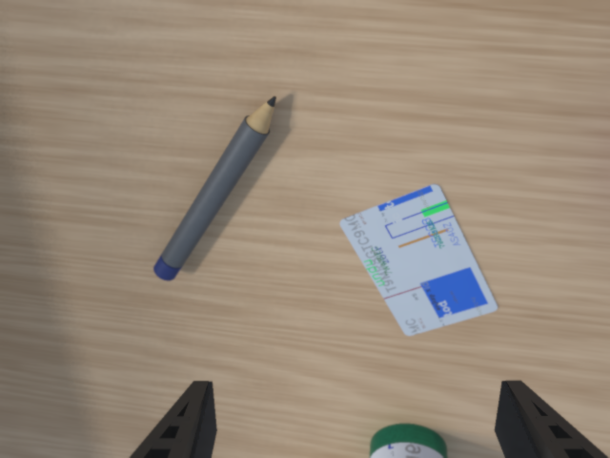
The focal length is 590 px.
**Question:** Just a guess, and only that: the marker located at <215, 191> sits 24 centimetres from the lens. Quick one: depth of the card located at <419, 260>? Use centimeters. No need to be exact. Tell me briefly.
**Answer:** The depth of the card located at <419, 260> is 31 centimetres.

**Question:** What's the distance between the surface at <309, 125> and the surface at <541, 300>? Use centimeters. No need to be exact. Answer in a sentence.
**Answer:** A straight line from the surface at <309, 125> to the surface at <541, 300> would be 15 centimetres long.

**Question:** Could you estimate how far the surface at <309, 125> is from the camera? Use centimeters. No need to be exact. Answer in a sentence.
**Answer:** The range from the camera to the surface at <309, 125> is 28 centimetres.

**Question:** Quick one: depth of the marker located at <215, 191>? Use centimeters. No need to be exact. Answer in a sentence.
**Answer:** Along the camera's viewing axis, the marker located at <215, 191> is 29 centimetres out.

